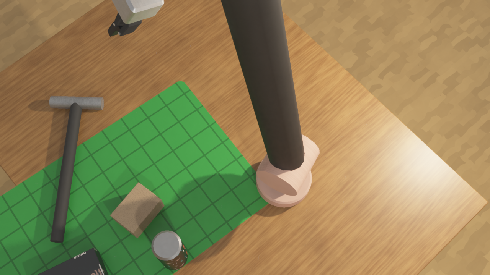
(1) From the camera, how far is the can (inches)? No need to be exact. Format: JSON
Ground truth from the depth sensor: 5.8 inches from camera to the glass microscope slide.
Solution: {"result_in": 38}
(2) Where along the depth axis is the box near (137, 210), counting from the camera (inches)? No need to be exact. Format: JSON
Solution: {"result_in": 42}
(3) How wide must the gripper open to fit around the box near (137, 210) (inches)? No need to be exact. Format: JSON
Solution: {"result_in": 3}
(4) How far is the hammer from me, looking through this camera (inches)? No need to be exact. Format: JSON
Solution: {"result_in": 45}
